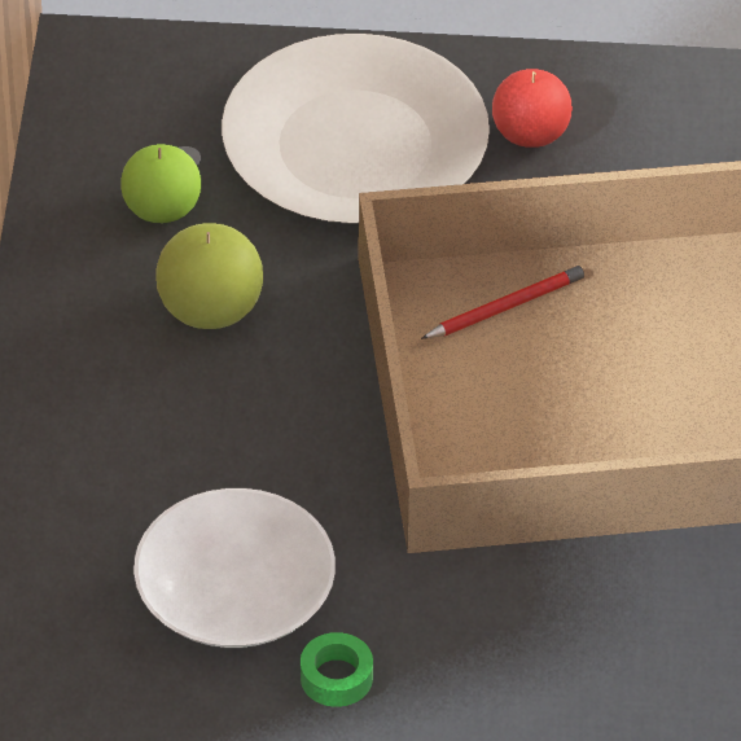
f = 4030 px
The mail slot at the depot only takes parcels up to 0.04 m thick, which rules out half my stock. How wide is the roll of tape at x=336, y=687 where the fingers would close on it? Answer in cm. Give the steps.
Distance from the camera ≈ 287.7 cm
Edges: (301, 669), (372, 669)
Size in the image = 372 - 301 = 71 px
Real size = distance from the camera · size in the image / focal length = 287.7 · 71 / 4030 = 5.1 cm
